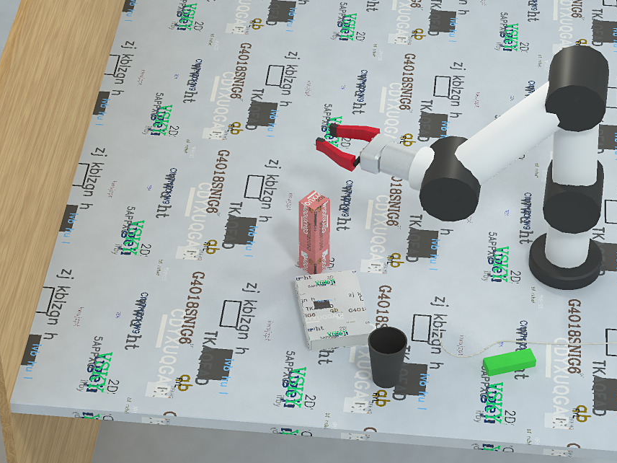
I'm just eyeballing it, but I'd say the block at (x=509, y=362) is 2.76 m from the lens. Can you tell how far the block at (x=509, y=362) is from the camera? about 3.69 m
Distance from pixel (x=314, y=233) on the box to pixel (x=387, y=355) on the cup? about 0.34 m
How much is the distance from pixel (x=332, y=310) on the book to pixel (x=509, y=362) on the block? about 0.35 m
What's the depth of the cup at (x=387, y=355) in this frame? about 3.59 m
